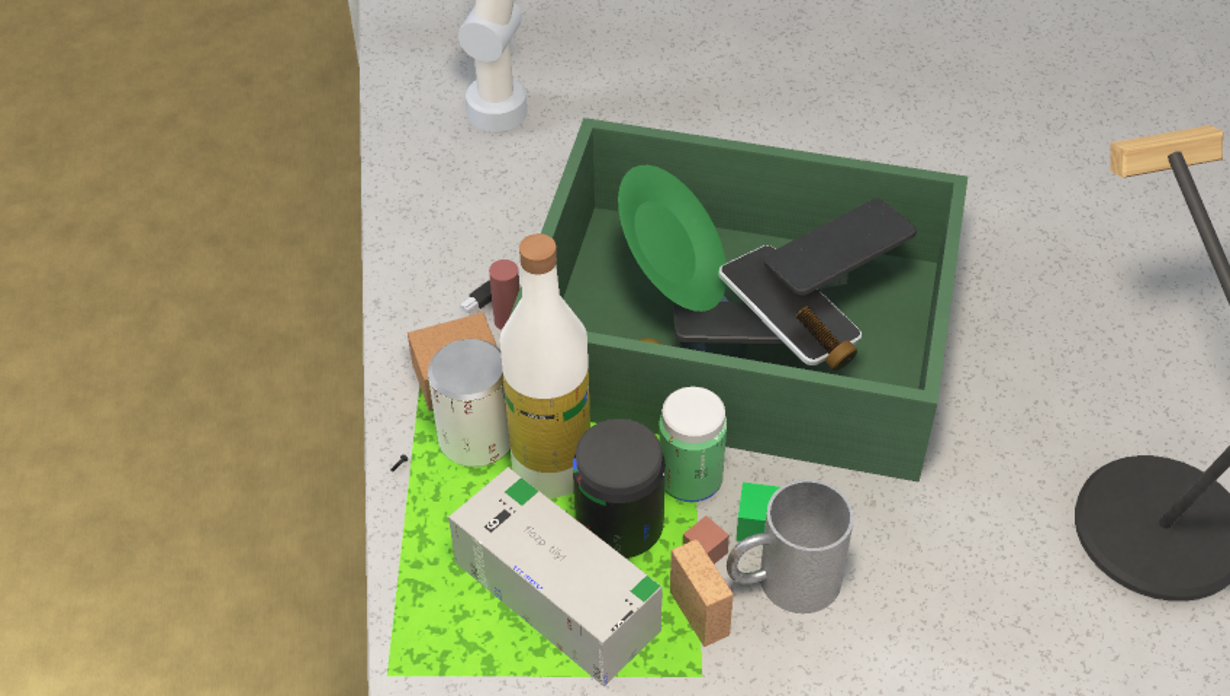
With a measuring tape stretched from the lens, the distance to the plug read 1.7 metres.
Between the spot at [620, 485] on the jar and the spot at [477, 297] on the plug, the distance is 0.4 metres.
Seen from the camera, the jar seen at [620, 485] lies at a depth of 1.4 metres.
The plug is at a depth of 1.7 metres.
